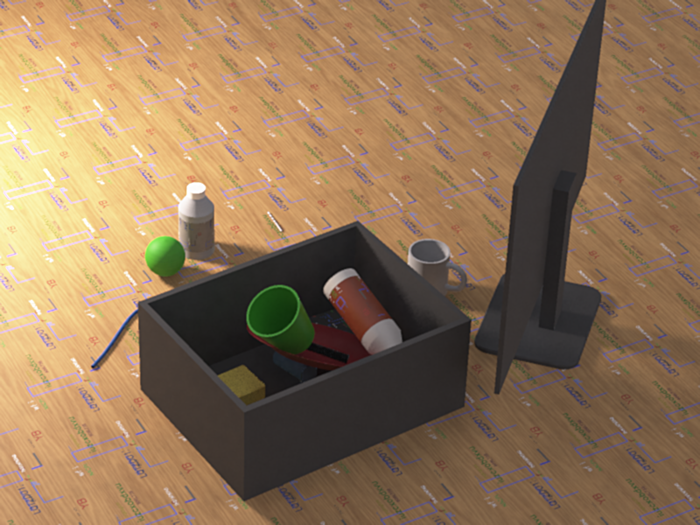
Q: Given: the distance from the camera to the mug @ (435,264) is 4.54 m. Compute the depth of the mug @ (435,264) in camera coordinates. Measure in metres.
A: 4.54 m
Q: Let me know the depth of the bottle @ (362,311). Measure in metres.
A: approx. 4.26 m
